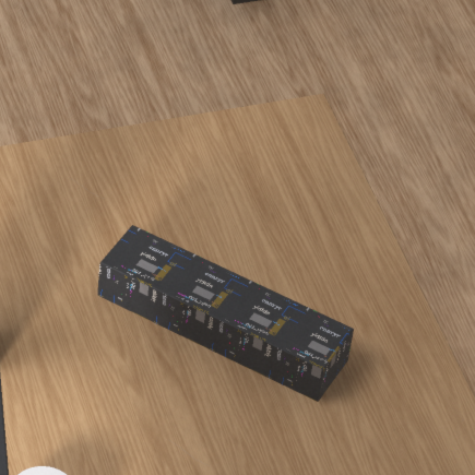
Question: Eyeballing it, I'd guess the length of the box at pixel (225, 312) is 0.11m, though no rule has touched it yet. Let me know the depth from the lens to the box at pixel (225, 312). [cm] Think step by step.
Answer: True size ≈ 20.2 cm
Opposite edges: (107, 255), (342, 368)
Size in the image = √((342 − 107)² + (368 − 255)²) = 261 px
Focal length ≈ 2440 px
Distance = focal length × true size ÷ size in the image = 2440 × 20.2 ÷ 261 = 188.8 cm
